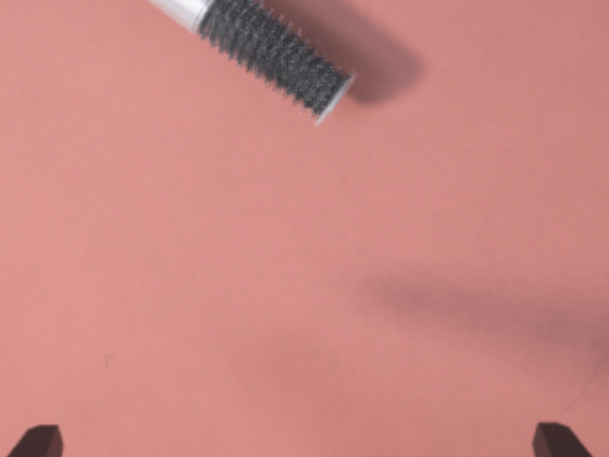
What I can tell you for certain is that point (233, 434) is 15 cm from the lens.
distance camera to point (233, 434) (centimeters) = 15
